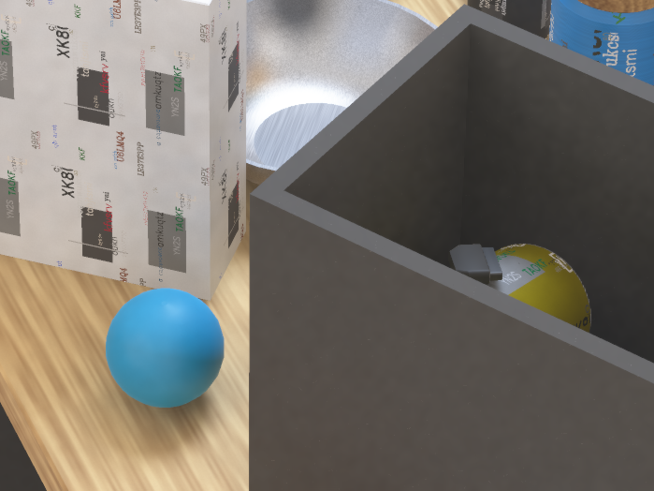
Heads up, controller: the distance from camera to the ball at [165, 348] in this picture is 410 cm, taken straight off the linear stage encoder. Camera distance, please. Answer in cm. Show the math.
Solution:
Distance ≈ 410.0 cm (given)
Answer: 410.0 cm
